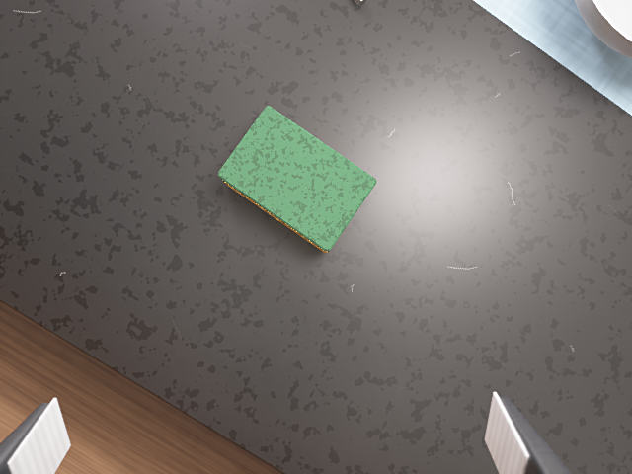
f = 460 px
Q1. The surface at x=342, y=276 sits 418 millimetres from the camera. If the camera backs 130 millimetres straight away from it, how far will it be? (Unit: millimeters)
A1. 548 millimetres

